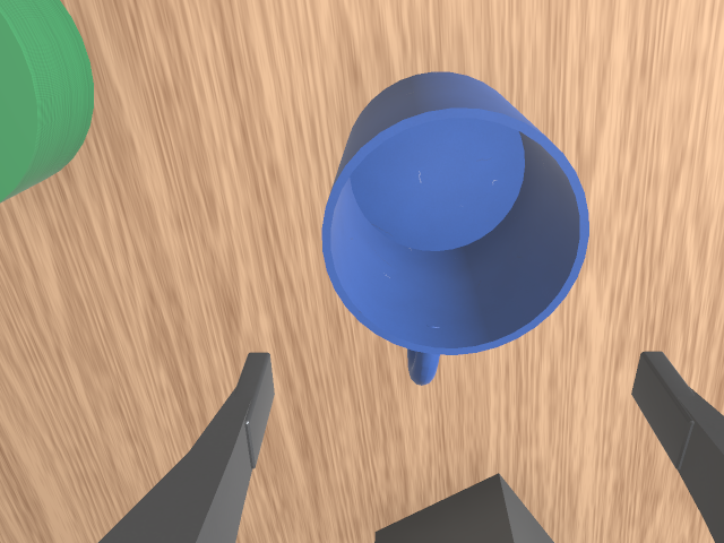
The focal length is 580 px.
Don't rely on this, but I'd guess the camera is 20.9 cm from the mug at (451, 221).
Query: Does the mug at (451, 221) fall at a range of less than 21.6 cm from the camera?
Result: Nope.
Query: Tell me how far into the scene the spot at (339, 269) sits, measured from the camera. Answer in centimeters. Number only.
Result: 21.1
